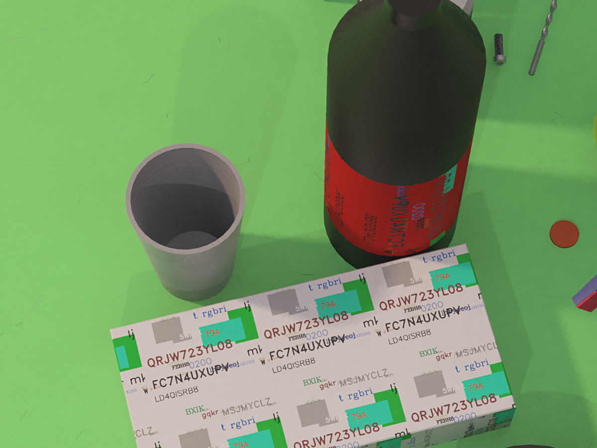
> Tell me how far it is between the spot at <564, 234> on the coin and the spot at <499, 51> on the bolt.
0.14 m
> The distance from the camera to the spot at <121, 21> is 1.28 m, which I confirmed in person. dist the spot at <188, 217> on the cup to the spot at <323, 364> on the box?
0.13 m
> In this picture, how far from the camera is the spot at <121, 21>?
1.28 m
